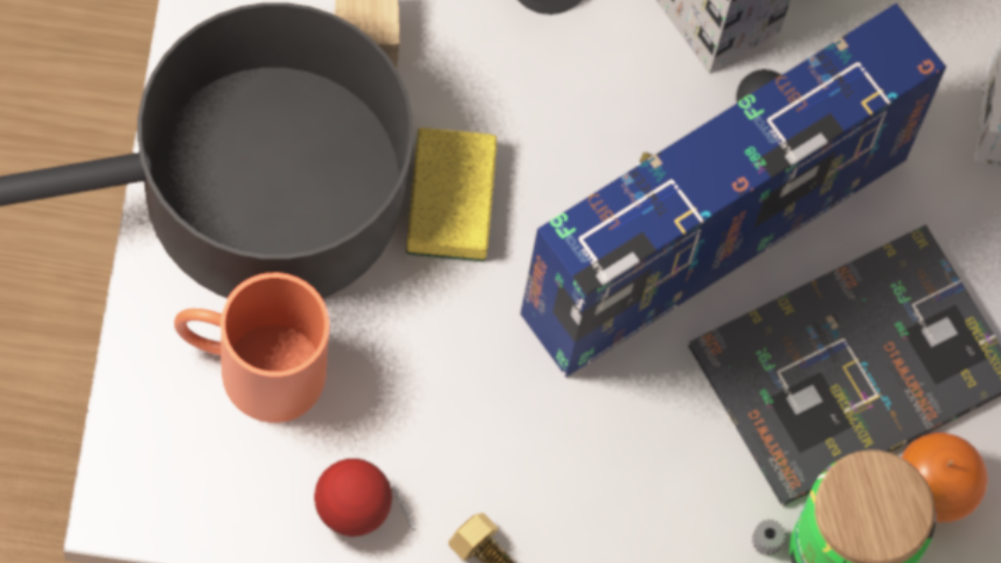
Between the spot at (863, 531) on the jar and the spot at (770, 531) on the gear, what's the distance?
around 0.4 ft
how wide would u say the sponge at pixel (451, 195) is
around 0.2 ft
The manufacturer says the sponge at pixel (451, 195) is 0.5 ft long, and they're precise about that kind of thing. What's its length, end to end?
0.5 ft
